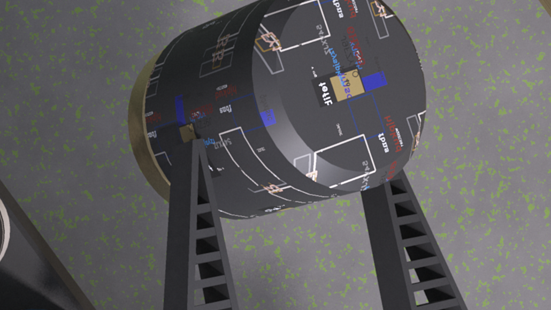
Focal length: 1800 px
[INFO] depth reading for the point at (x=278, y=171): 634 millimetres.
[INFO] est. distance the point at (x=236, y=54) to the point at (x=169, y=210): 63 millimetres.
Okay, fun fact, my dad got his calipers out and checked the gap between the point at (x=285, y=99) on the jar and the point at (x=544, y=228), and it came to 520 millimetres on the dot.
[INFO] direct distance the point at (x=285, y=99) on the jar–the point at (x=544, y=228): 520 millimetres.
